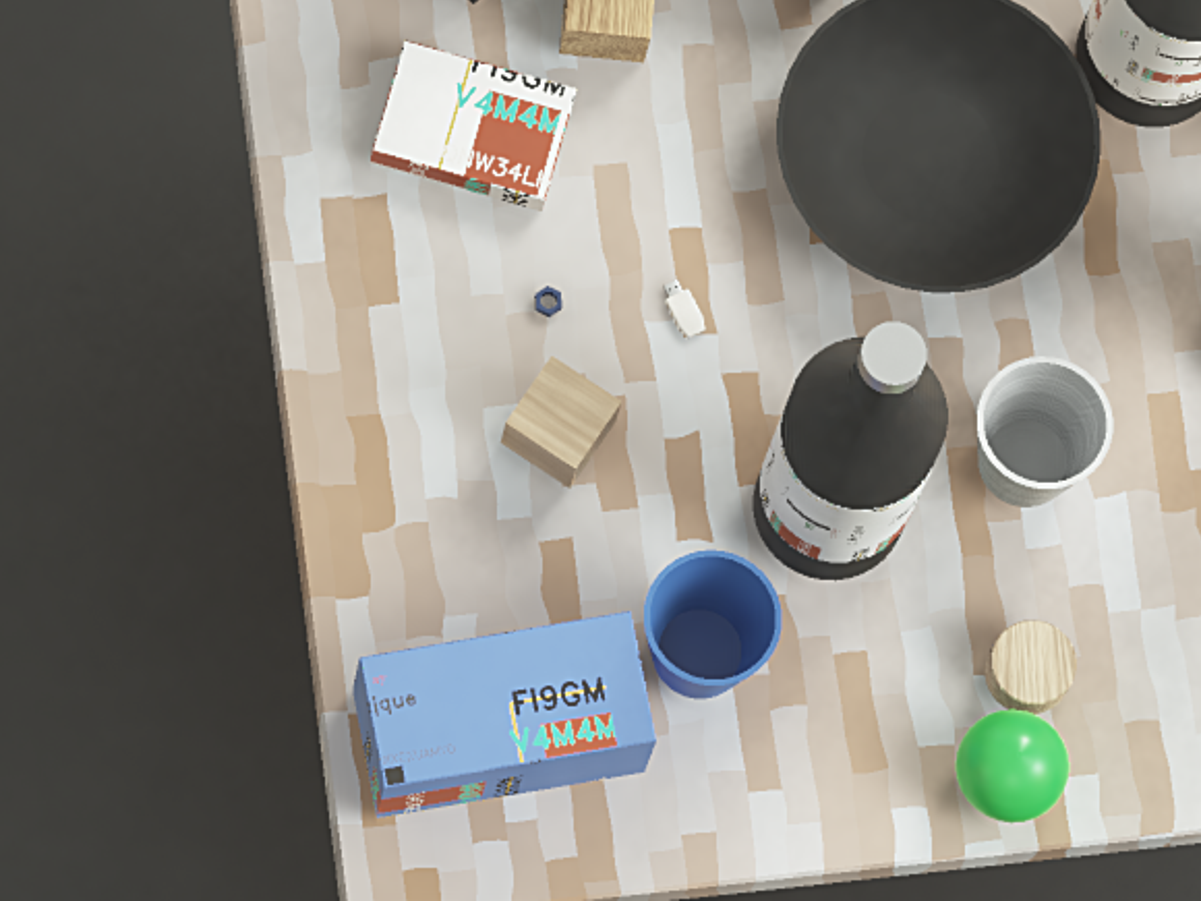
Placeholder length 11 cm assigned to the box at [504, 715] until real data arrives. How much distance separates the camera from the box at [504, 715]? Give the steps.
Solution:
Actual size ≈ 13.8 cm
Edge pixels: (363, 738), (644, 690)
Size in pixels = sqrt((644 - 363)^2 + (738 - 690)^2) = 285 px
Focal length ≈ 8050 px
Depth = focal length * actual size / size in pixels = 8050 * 13.8 / 285 = 389.8 cm
